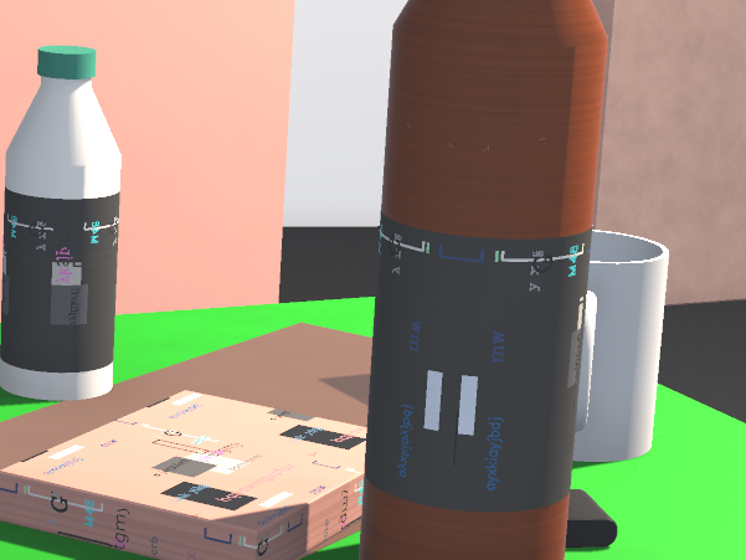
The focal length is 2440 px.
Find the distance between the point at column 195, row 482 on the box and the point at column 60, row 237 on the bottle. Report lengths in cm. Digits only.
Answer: 21.8
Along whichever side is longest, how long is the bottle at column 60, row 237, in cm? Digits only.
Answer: 18.3
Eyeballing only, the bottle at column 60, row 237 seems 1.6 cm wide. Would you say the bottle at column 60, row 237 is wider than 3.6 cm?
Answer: Yes
